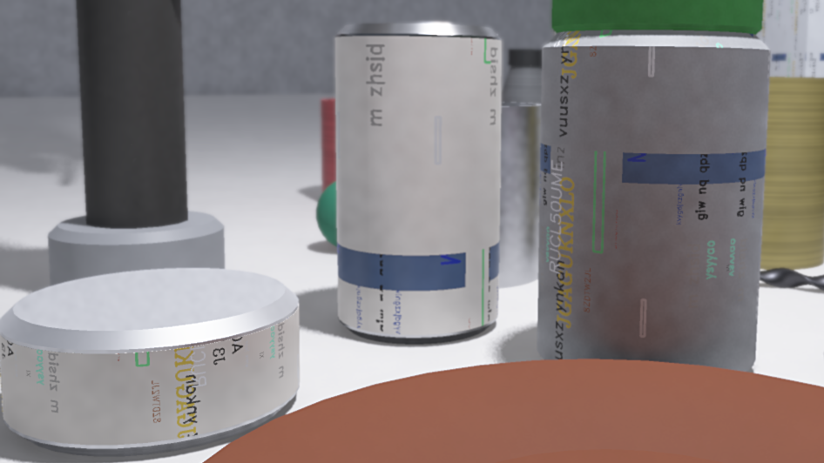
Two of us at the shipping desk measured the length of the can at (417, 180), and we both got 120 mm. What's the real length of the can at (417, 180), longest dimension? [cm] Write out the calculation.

Actual size ≈ 12.0 cm (from the question)
So the length is 12.0 cm.
